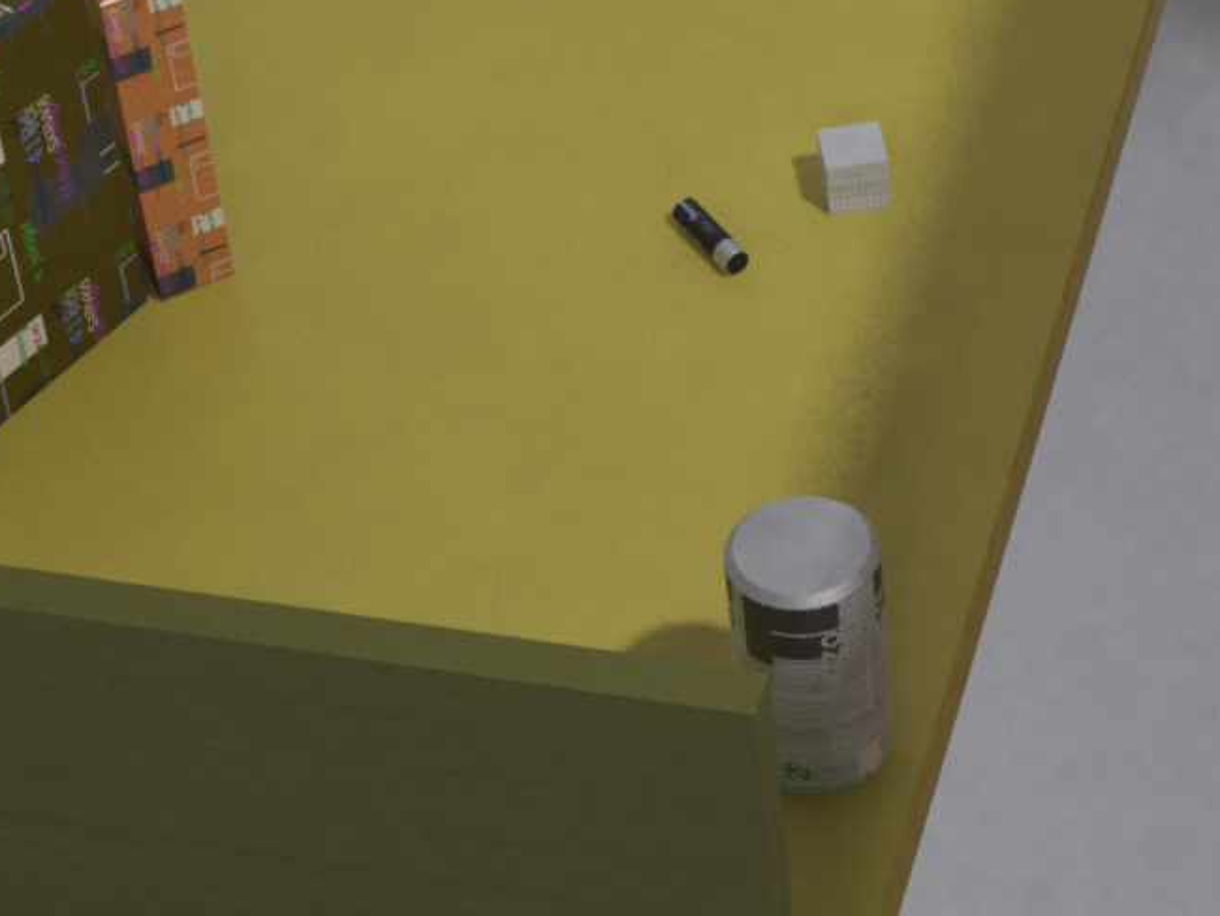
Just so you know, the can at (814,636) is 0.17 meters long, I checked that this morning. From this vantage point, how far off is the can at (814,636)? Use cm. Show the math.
Actual size ≈ 17.0 cm (your figure)
Opposite edges: (797, 496), (820, 793)
Size in pixels = √((820 - 797)² + (793 - 496)²) = 298 px
Focal length ≈ 4350 px
Distance = focal length · actual size / size in pixels = 4350 · 17.0 / 298 = 248.2 cm
